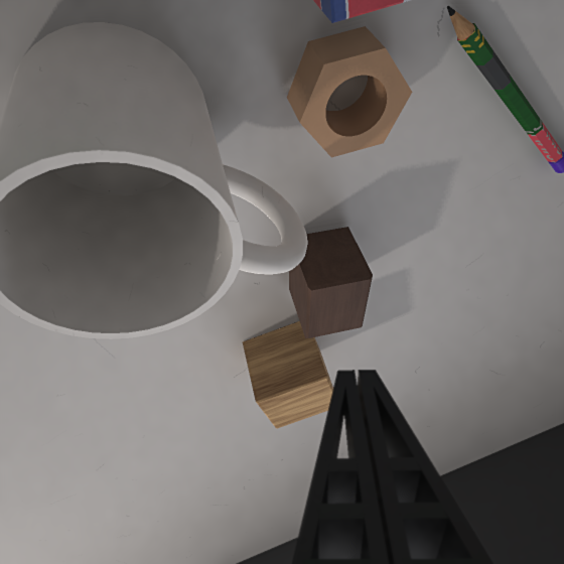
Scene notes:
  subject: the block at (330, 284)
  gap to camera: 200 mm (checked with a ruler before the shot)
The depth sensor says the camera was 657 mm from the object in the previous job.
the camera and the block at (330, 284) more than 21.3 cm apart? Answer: No.
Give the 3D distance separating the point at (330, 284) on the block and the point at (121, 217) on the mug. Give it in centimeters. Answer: 8.9 cm.
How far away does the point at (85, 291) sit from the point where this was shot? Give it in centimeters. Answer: 14.1 cm.
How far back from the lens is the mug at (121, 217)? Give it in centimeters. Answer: 17 cm.
